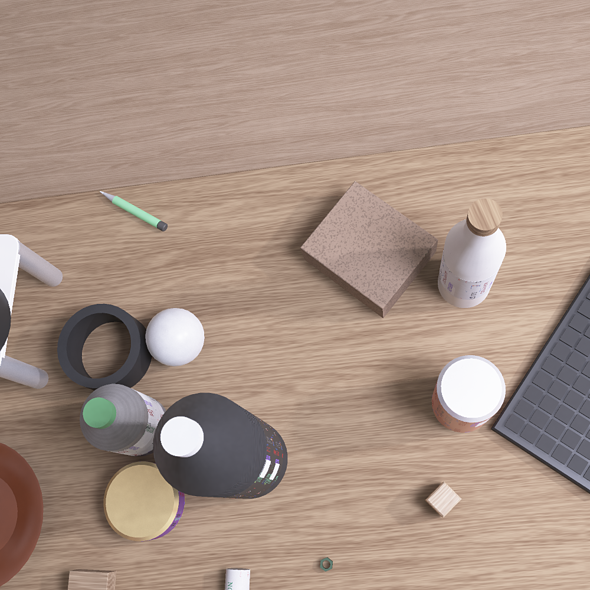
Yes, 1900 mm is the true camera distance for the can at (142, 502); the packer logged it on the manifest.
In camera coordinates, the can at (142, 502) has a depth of 1900 mm.
